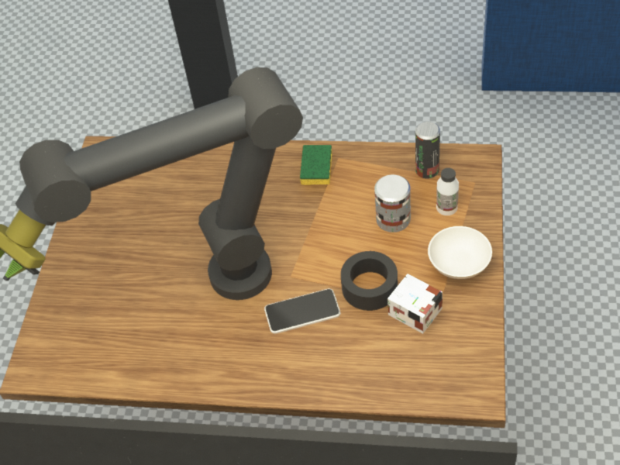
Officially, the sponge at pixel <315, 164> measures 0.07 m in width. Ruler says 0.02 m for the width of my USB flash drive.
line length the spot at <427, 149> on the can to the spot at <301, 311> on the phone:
0.47 m
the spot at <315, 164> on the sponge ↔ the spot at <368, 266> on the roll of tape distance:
0.32 m
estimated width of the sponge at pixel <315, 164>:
0.07 m
